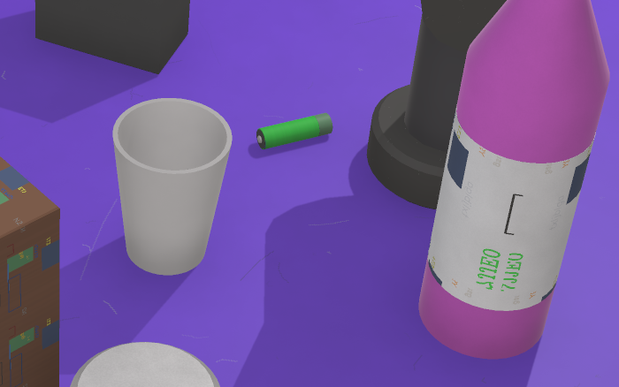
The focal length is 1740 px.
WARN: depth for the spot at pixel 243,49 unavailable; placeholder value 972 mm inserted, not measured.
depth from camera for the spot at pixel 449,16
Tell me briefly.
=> 1023 mm or so.
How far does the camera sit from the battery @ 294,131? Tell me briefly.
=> Estimated at 1144 mm.
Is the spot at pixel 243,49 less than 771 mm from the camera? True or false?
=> false
